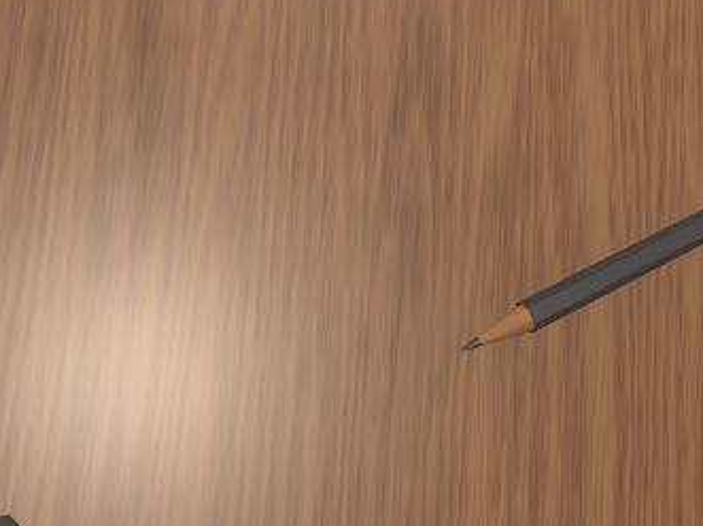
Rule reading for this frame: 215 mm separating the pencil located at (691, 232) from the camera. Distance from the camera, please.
215 mm
